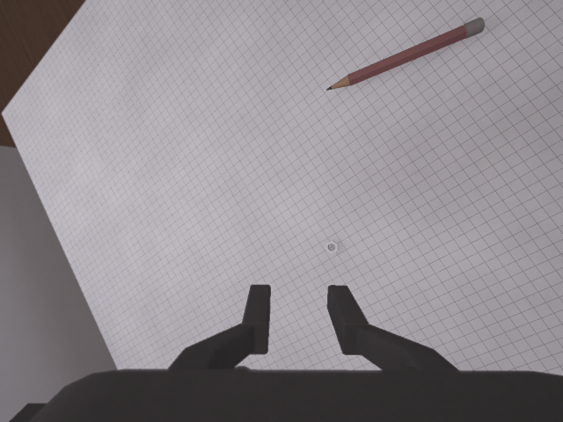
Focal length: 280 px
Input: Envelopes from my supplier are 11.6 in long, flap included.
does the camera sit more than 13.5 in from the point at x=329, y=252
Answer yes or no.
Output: No
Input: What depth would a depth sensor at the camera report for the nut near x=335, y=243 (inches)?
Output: 9.3 in
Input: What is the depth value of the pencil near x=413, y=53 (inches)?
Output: 8.2 in
